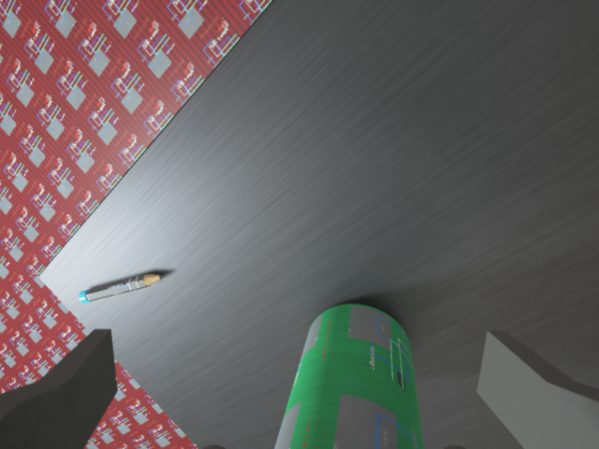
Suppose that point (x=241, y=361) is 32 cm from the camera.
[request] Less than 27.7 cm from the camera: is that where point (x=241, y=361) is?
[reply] Nope.
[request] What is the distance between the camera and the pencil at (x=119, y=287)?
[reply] That's 30.7 cm.
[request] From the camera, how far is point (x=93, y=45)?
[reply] The camera is 133.7 cm from point (x=93, y=45).
